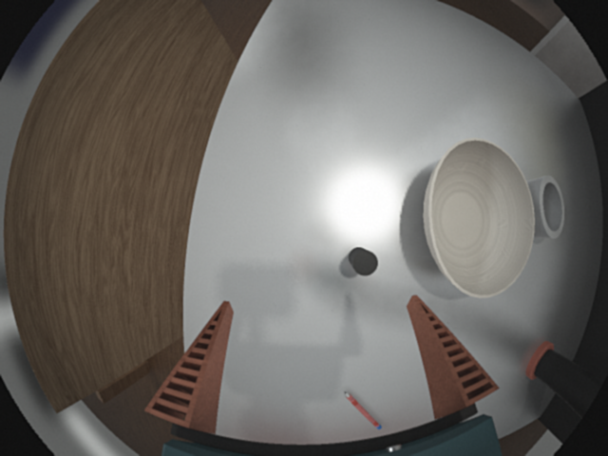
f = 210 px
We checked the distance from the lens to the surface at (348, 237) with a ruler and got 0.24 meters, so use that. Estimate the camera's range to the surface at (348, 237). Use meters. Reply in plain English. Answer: The depth is 0.24 meters.
